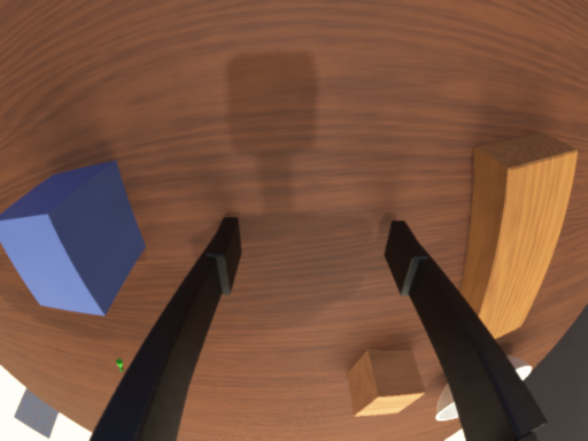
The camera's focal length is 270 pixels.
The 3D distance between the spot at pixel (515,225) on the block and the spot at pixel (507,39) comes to 9.1 centimeters.
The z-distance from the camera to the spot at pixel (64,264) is 7.9 centimeters.
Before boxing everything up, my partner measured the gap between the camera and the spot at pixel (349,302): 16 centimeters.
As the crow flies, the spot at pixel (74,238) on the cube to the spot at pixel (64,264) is 1.1 centimeters.
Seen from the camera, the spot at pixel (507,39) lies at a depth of 7.9 centimeters.
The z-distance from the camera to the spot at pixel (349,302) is 16 centimeters.
